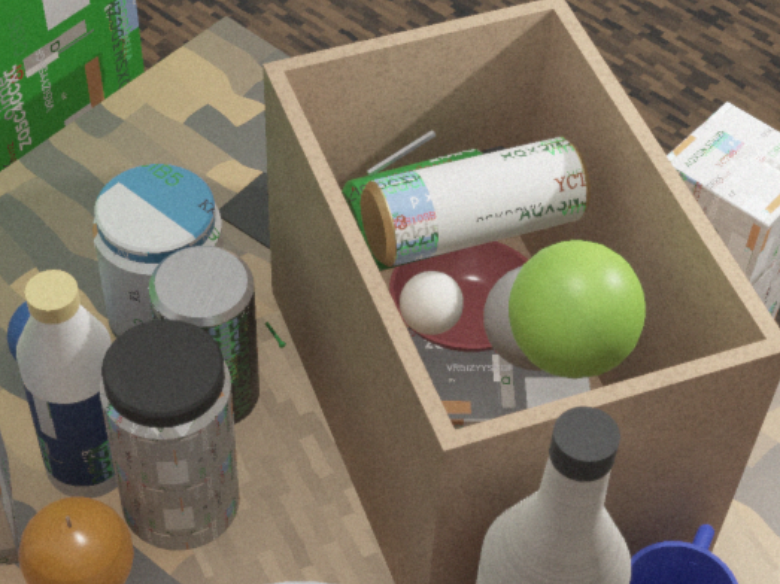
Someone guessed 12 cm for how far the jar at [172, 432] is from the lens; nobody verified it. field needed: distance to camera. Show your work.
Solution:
Physical size ≈ 7.2 cm
Edges: (109, 439), (233, 430)
Apparent size = √((233 - 109)² + (439 - 430)²) = 124 px
Focal length ≈ 1580 px
Depth = focal length · physical size / apparent size = 1580 · 7.2 / 124 = 91.7 cm
